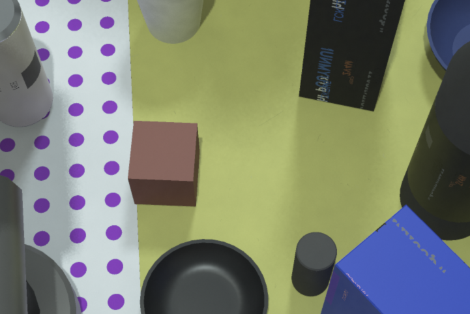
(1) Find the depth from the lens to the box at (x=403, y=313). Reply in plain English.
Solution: The distance between the lens and the box at (x=403, y=313) is 53.3 cm.
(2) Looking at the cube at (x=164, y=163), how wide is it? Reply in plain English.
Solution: In reality, the cube at (x=164, y=163) is 5.4 cm wide.
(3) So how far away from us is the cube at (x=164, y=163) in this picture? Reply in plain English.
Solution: The depth of the cube at (x=164, y=163) is 70.8 cm.
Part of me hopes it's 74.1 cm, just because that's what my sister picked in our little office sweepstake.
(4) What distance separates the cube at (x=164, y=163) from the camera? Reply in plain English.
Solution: The distance between the lens and the cube at (x=164, y=163) is 70.8 cm.
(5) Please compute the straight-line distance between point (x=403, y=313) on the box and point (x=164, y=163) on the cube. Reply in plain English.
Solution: Going straight from point (x=403, y=313) on the box to point (x=164, y=163) on the cube covers 25.2 cm.
